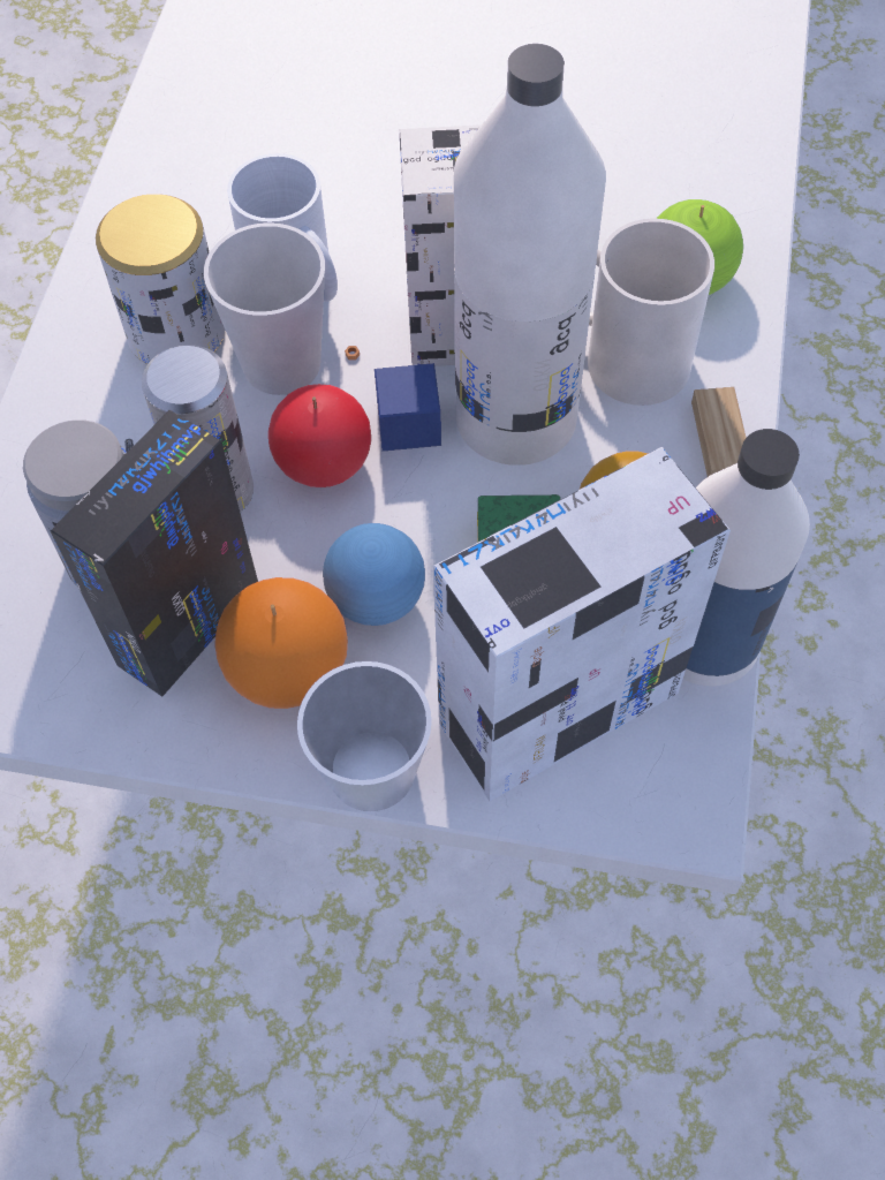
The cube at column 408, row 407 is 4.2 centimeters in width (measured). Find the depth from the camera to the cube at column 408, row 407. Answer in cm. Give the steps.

Actual span = 4.2 cm (from the question)
Edges: (378, 409), (439, 404)
Span in the image = √((439 − 378)² + (409 − 404)²) = 61 px
Focal length ≈ 1380 px
Depth = focal length × actual span ÷ span in the image = 1380 × 4.2 ÷ 61 = 95.0 cm
